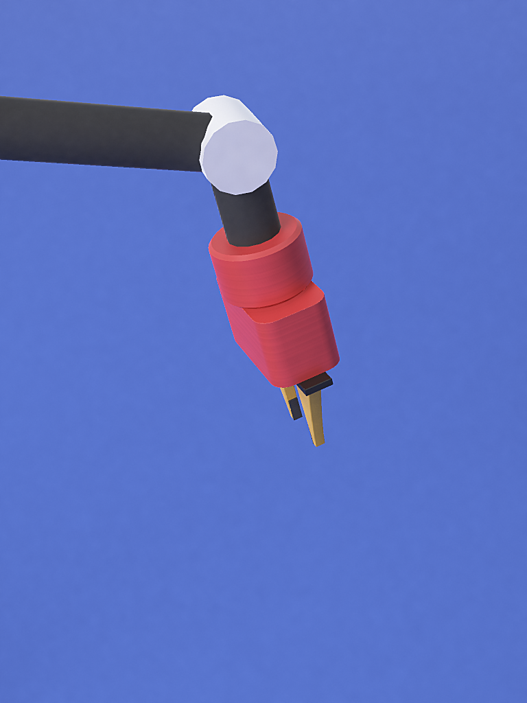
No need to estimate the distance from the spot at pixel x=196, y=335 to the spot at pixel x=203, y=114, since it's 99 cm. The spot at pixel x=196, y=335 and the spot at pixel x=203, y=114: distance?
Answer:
99 cm.
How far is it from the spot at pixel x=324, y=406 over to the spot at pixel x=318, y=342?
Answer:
73.8 cm.
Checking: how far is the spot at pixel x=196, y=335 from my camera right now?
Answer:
171.9 cm.
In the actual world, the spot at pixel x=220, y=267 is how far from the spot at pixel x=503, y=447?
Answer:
74.3 cm.
